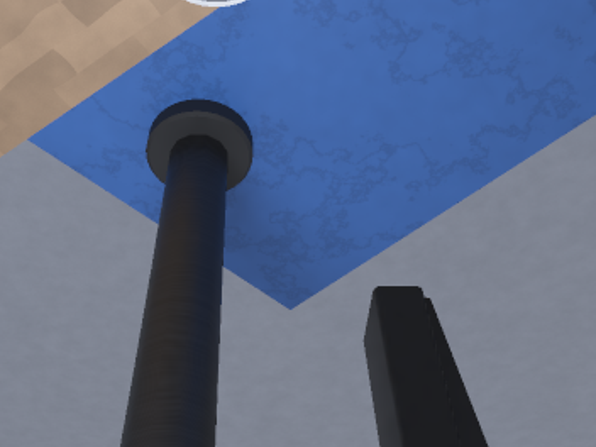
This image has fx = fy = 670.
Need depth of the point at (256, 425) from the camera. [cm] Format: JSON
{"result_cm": 261.8}

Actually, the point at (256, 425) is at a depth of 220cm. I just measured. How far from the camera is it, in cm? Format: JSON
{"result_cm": 220}

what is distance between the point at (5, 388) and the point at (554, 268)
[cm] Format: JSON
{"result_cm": 160}

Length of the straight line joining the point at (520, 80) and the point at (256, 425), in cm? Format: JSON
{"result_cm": 191.8}

